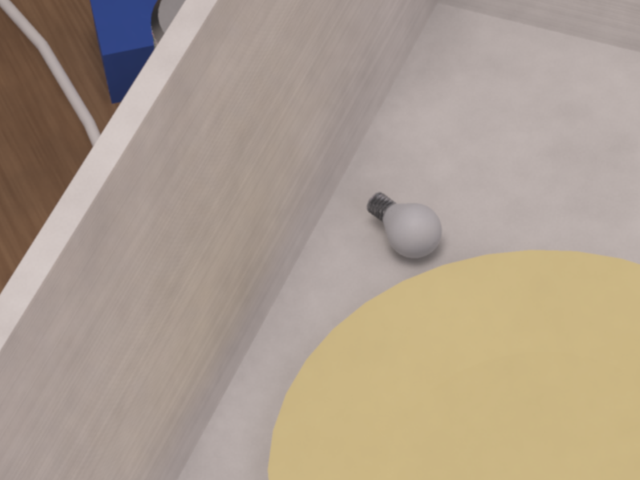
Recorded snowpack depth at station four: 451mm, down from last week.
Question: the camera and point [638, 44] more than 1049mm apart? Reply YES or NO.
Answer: YES

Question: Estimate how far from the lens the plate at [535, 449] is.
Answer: about 1168mm

